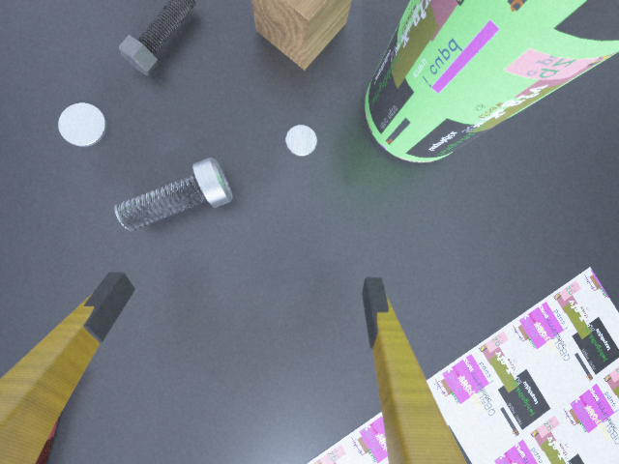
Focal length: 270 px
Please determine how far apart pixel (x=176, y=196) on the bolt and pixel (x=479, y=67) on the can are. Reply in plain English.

I get 134 mm.

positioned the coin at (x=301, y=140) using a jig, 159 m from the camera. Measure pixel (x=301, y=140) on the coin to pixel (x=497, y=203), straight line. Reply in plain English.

Straight line: 128 mm.

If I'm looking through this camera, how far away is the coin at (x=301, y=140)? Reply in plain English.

About 159 mm, going by the photo. Is 159 m a typo?

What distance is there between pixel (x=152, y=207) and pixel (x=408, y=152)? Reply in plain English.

138 mm

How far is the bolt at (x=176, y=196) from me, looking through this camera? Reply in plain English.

The depth is 135 mm.

